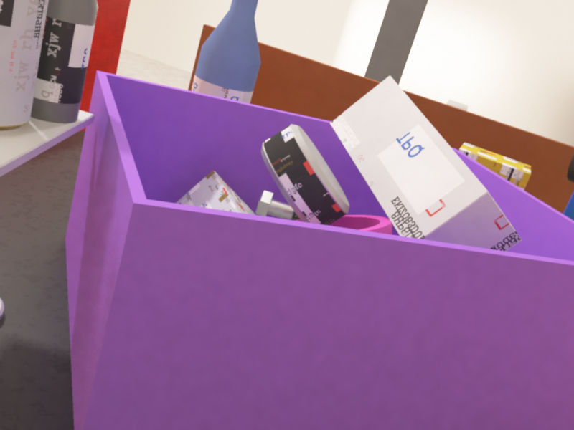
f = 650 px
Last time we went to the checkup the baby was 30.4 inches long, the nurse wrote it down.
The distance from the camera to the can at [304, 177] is 19.1 inches.
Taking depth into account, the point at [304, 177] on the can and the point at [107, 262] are 6.6 inches apart.
